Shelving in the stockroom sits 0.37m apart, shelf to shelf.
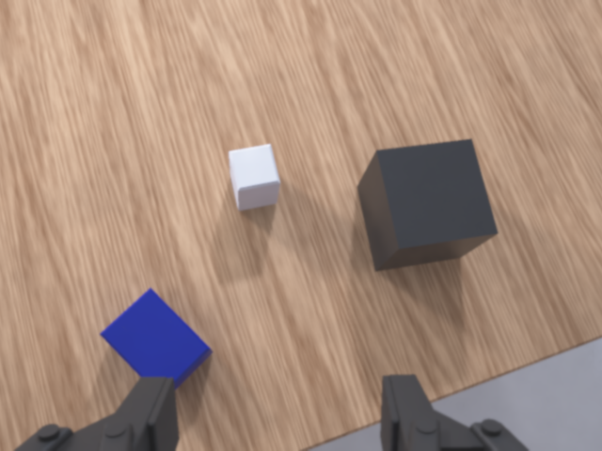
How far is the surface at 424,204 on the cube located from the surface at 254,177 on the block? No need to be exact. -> Roughly 0.1m
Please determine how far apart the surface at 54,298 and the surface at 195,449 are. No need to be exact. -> Roughly 0.12m
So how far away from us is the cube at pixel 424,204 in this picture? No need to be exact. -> Roughly 0.31m
